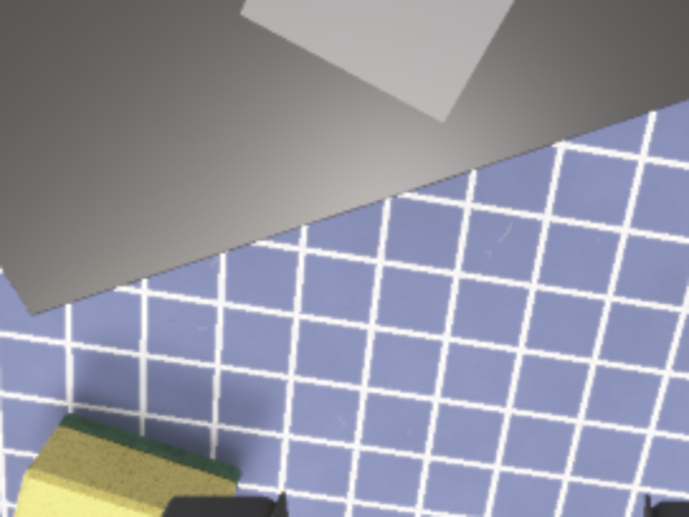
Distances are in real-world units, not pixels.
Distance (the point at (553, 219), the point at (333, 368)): 3.4 inches.
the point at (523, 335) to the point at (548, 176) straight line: 2.1 inches.
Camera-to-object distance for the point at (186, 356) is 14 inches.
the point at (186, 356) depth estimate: 14 inches.
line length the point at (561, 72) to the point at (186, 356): 6.5 inches.
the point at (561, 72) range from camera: 10 inches.
